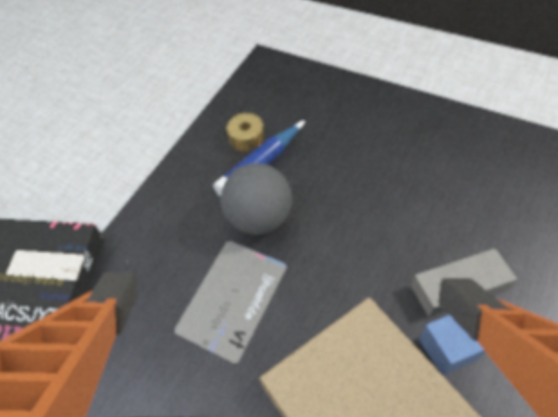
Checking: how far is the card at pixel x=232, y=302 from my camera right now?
Roughly 38.6 centimeters.
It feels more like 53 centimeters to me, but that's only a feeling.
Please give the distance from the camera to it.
The card at pixel x=232, y=302 sits about 38.6 centimeters away.
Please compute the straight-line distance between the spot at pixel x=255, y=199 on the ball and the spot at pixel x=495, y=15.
~47.4 centimeters
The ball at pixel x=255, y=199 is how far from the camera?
I'd say 37.6 centimeters.
